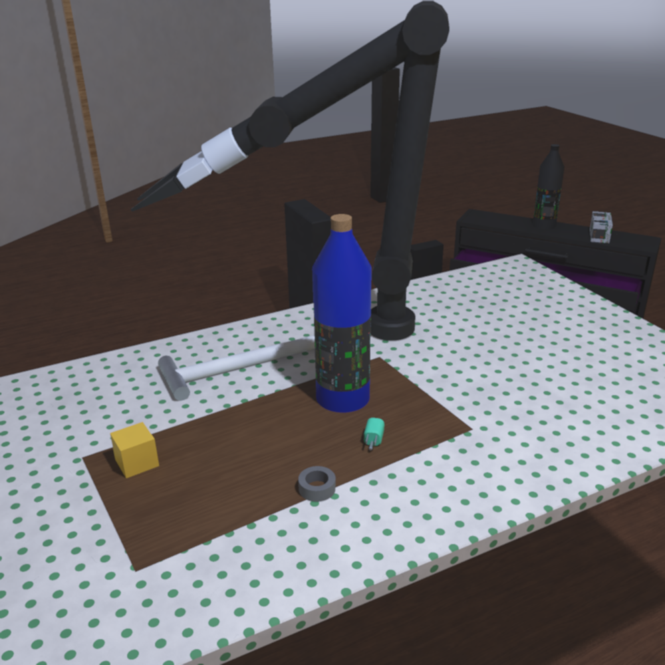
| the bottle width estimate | 9 centimeters |
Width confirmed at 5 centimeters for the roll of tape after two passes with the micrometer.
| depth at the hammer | 126 centimeters |
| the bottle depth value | 108 centimeters |
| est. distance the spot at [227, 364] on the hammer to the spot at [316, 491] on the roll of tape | 37 centimeters |
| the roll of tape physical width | 5 centimeters |
